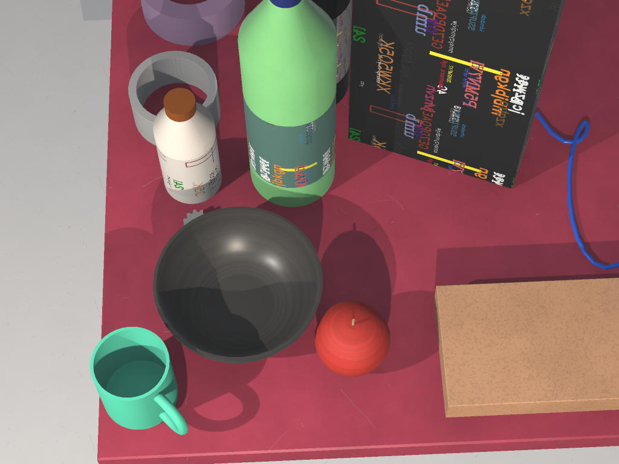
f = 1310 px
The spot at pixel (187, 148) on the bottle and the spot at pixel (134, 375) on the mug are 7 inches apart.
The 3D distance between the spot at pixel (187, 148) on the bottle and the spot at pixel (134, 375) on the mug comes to 7 inches.
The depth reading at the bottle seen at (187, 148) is 39.2 inches.
